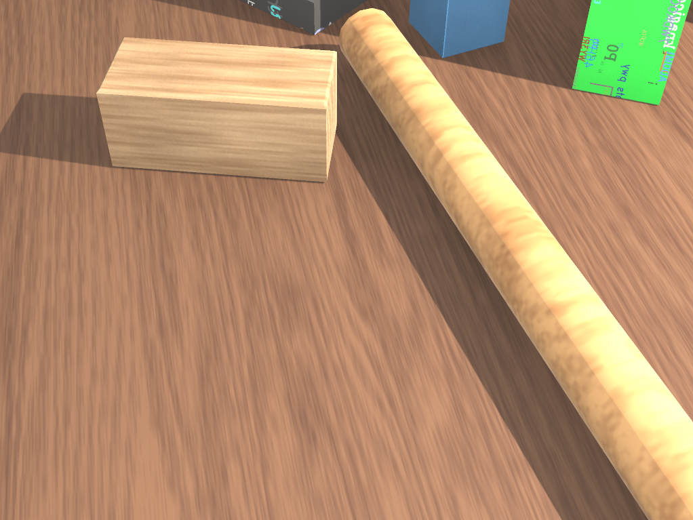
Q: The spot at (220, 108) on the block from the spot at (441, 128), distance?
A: Roughly 7.9 cm.
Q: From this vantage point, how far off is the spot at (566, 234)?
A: Roughly 33.8 cm.
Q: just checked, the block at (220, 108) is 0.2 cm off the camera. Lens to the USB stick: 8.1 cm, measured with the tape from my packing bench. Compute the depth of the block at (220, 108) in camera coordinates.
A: It looks closer to 33.5 cm, so I'd double-check that 0.2 cm.
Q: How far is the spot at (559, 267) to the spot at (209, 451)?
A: Roughly 12 cm.
